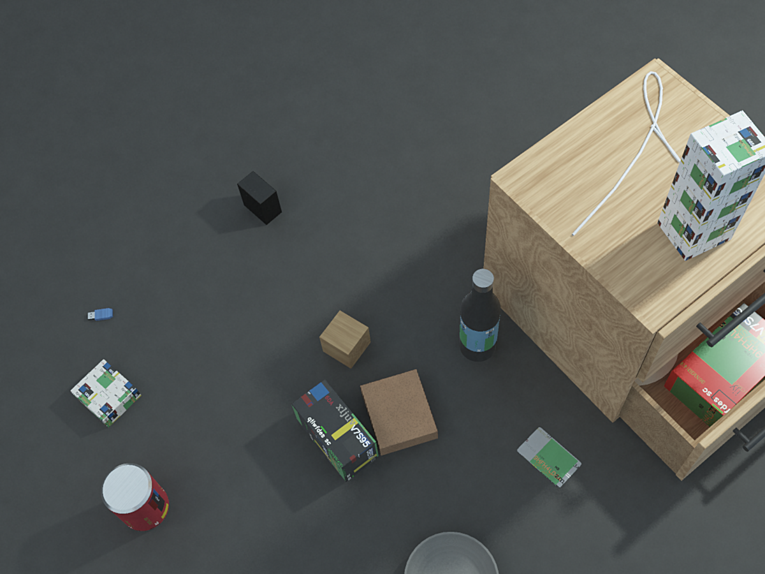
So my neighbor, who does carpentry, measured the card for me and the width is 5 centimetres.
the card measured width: 5 centimetres
